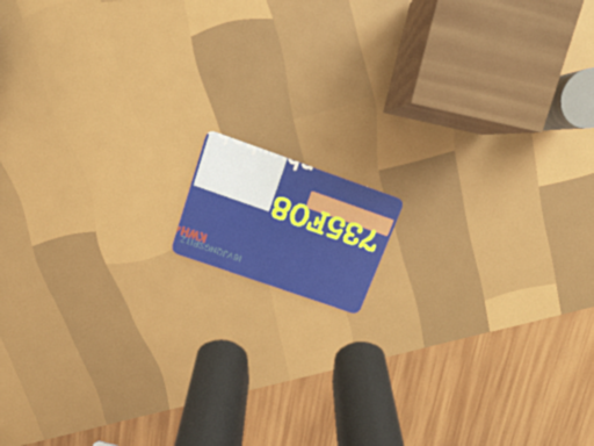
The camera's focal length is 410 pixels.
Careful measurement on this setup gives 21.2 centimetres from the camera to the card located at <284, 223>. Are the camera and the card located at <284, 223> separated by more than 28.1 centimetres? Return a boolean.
False
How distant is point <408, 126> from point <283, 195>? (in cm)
7.2 centimetres
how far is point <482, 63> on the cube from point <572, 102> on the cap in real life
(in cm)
5.4 centimetres
